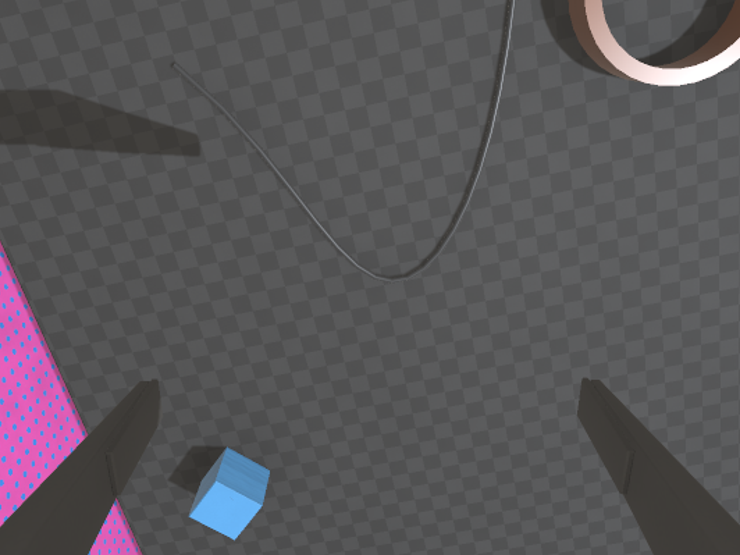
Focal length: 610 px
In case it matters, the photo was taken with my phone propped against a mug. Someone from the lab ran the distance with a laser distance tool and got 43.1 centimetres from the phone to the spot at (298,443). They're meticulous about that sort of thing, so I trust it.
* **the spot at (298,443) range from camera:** 43.1 centimetres
